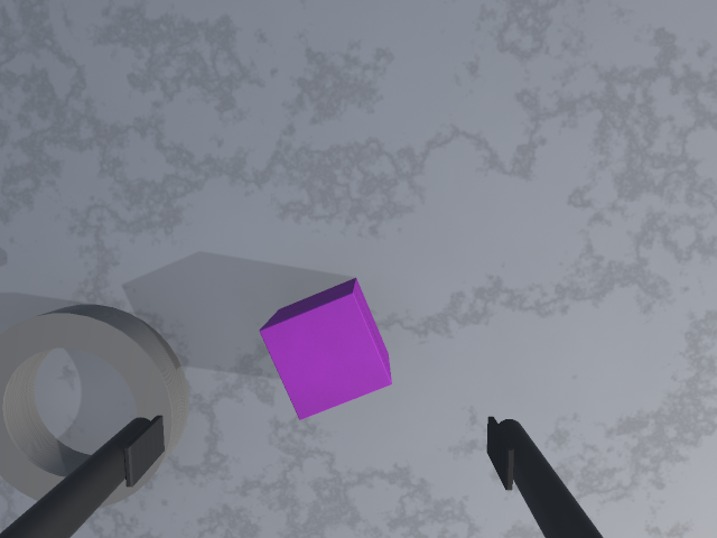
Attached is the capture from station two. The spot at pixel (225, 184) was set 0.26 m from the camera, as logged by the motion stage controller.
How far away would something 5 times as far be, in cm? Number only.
130
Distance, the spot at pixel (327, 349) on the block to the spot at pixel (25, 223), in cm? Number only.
19.4
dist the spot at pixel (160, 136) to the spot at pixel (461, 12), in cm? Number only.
17.6
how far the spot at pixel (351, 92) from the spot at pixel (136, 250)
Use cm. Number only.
15.1
